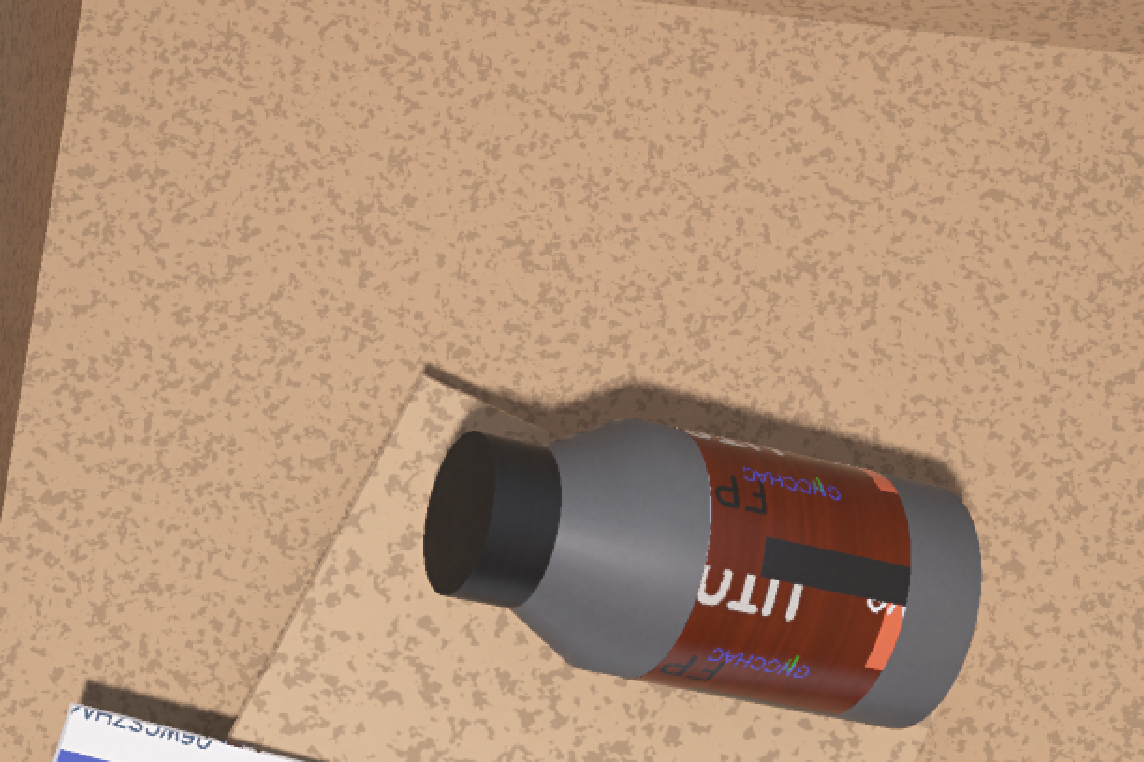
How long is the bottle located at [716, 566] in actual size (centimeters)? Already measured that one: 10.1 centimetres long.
You said it's 10.1 centimetres.
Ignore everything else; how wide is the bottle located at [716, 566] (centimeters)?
4.5 centimetres
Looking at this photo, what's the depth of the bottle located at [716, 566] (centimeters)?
Depth: 61.5 centimetres.
